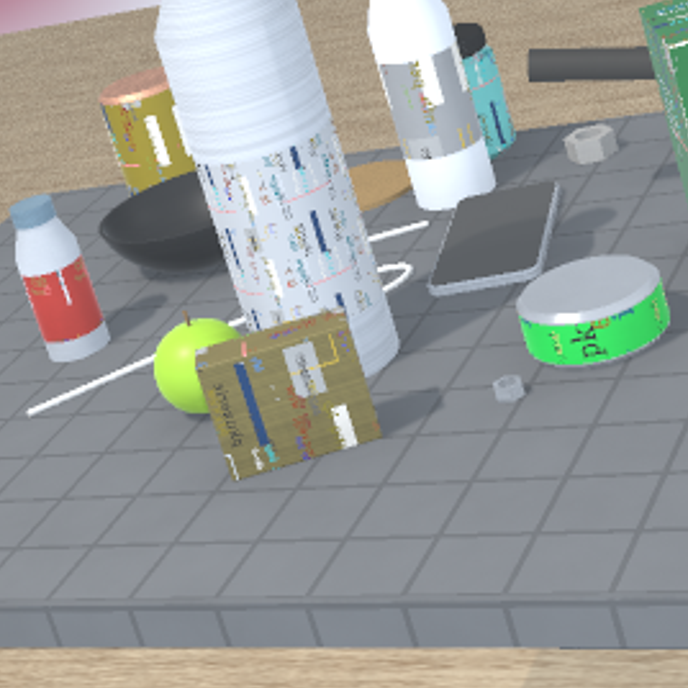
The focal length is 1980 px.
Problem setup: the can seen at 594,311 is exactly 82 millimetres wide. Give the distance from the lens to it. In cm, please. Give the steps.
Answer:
Actual span ~ 8.2 cm (given)
Endpoints: (524, 329), (664, 294)
Span in the image = sqrt((664 - 524)**2 + (329 - 294)**2) = 144 px
Distance = focal length * actual span / span in the image = 1980 * 8.2 / 144 = 112.7 cm
